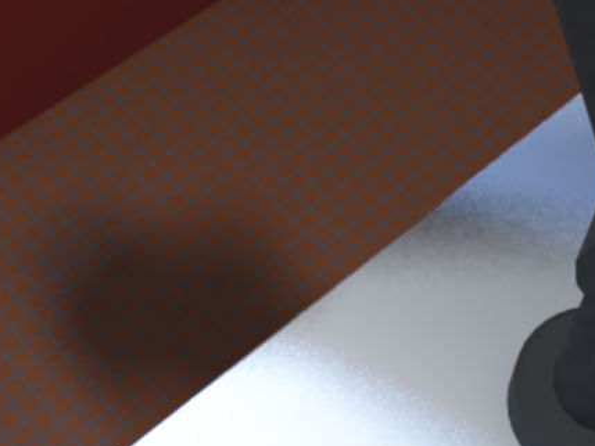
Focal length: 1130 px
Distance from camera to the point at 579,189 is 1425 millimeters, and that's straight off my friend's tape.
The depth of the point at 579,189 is 1425 millimeters.
